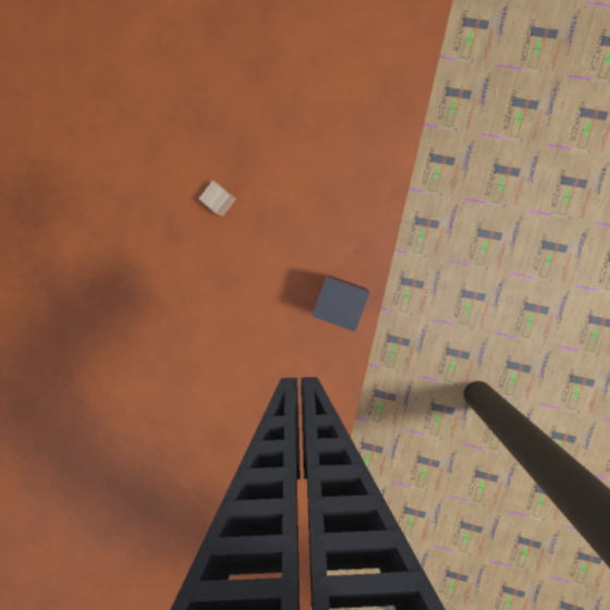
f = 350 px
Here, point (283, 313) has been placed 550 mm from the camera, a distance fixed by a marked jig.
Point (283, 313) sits 550 mm from the camera.
